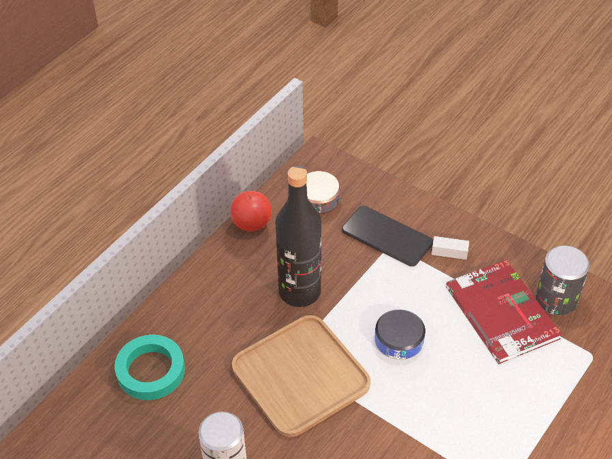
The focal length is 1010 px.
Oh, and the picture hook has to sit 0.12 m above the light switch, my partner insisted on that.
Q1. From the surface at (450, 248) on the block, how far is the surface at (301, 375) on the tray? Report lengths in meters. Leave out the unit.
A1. 0.37

